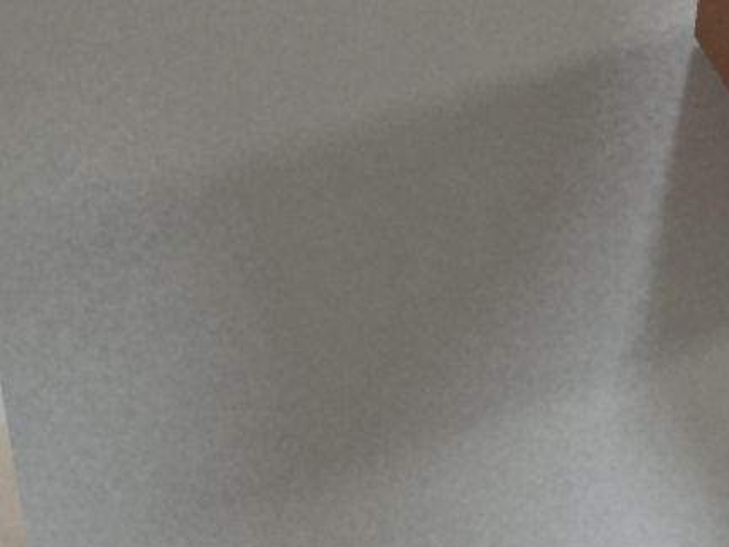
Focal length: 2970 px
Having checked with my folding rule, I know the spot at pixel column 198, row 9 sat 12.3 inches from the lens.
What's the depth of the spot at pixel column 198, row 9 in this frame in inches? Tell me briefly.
The camera is 12.3 inches from the spot at pixel column 198, row 9.
